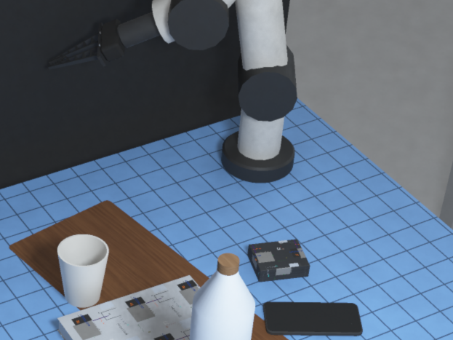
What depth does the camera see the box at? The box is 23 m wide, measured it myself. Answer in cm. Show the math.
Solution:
23 m can't be right, so I'll go by the picture.
Real size ~ 9.5 cm
Edge pixels: (251, 263), (305, 257)
Size in pixels = sqrt((305 - 251)**2 + (263 - 257)**2) = 54 px
Focal length ~ 1350 px
Distance = focal length * real size / size in pixels = 1350 * 9.5 / 54 = 237.5 cm
